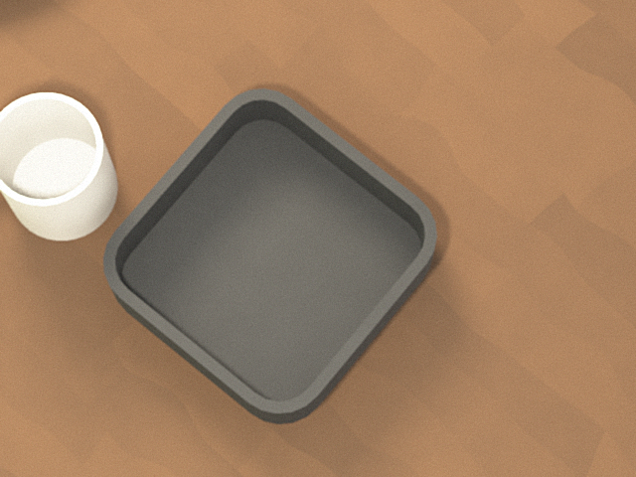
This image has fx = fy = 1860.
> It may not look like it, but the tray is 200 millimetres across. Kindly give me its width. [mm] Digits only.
200
